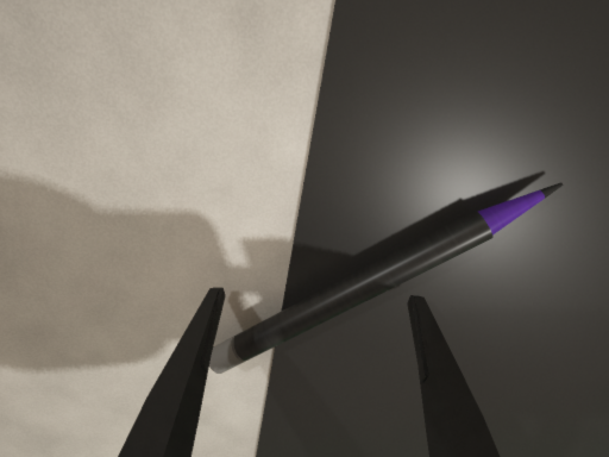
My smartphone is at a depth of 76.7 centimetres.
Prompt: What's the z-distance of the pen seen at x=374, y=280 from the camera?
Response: About 11.4 centimetres

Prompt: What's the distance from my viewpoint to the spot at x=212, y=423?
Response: About 16 centimetres

